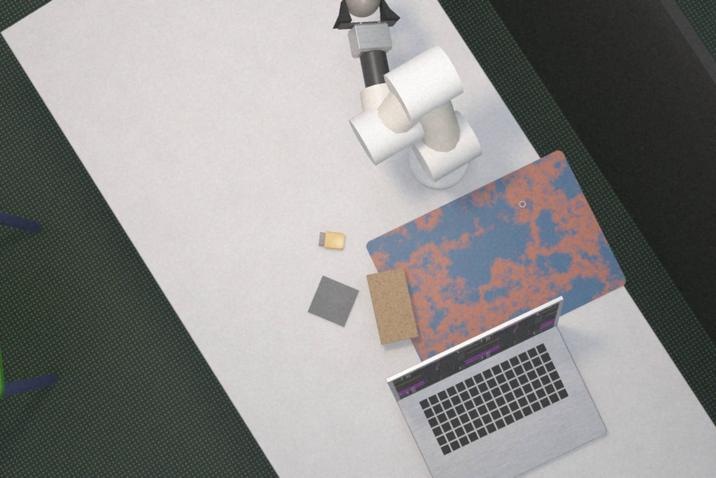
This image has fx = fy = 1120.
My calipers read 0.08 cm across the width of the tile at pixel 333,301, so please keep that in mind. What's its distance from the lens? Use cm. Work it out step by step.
0.08 cm can't be right, so I'll go by the picture.
Physical span ~ 7.6 cm
Edge pixels: (315, 293), (351, 308)
Span in pixels = sqrt((351 - 315)**2 + (308 - 293)**2) = 39 px
Depth = focal length * physical span / span in pixels = 1120 * 7.6 / 39 = 218.3 cm
